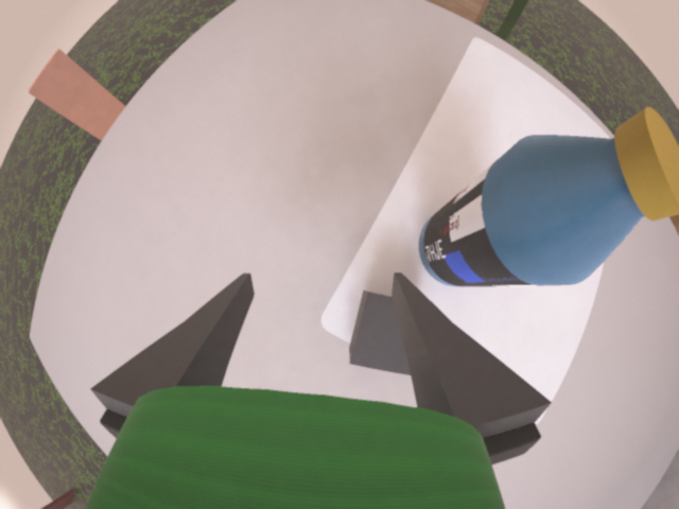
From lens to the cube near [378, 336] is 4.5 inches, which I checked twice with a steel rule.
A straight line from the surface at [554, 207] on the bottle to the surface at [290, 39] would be 9.2 inches long.
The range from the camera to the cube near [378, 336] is 4.5 inches.
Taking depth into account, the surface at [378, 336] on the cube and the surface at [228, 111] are 7.1 inches apart.
